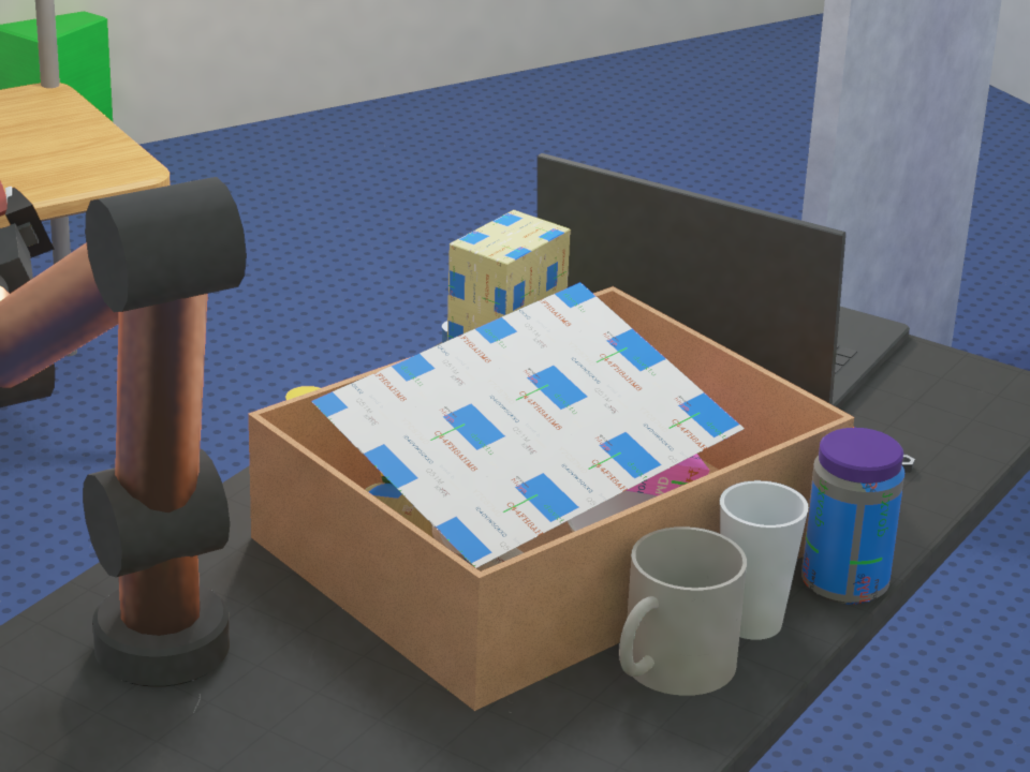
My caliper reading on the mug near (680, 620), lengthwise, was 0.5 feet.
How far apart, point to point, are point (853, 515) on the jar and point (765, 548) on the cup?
I get 0.4 feet.
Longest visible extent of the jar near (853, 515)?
0.5 feet end to end.
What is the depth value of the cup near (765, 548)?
Depth: 6.7 feet.
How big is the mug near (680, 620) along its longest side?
0.5 feet, going by the figure you gave.
